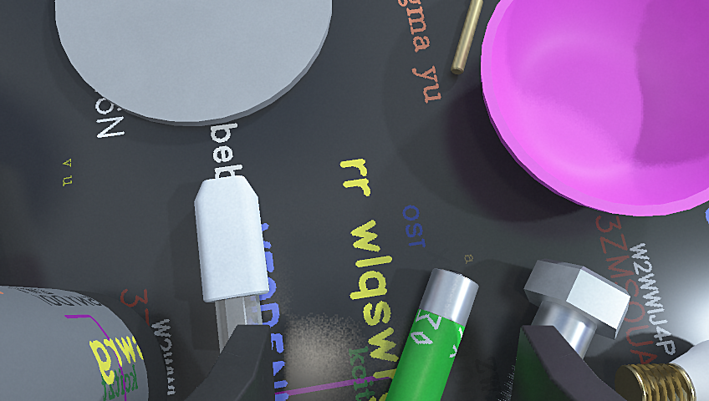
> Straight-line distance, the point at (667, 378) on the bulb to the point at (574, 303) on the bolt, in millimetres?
34 millimetres
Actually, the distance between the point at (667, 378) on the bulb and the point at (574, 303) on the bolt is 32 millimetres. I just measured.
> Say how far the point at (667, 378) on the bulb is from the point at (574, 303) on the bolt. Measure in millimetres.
32 millimetres
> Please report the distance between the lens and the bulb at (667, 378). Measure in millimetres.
120 millimetres
